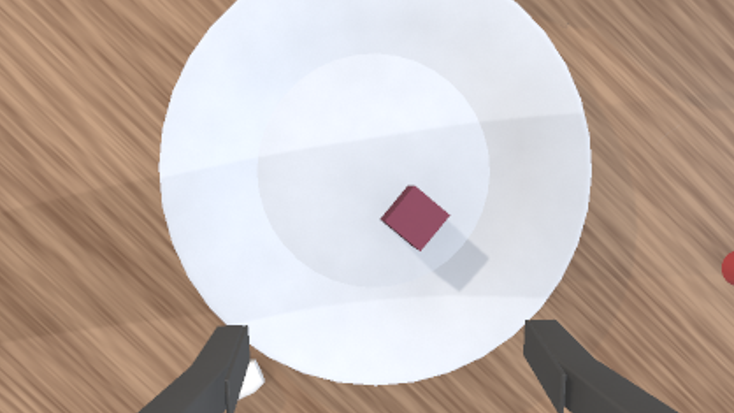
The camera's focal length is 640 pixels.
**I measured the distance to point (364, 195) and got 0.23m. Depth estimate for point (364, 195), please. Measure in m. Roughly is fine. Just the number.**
0.23

